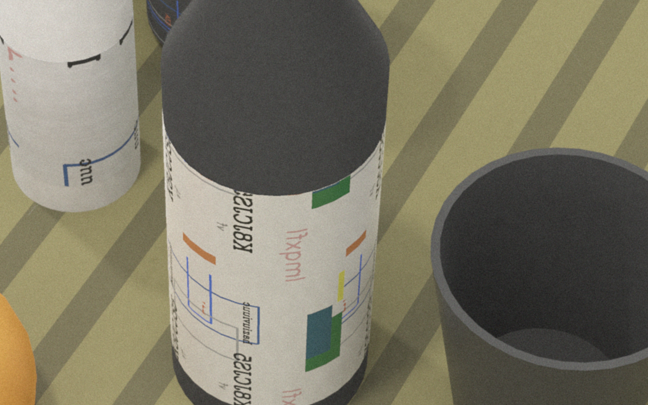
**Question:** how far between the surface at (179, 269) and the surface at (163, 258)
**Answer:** 9 cm

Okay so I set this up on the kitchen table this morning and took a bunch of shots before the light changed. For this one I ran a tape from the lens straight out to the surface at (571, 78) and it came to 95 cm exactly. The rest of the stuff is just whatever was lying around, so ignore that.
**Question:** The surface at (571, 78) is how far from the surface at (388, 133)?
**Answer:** 8 cm

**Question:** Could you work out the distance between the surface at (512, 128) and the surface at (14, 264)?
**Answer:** 21 cm

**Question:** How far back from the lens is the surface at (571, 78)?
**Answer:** 95 cm

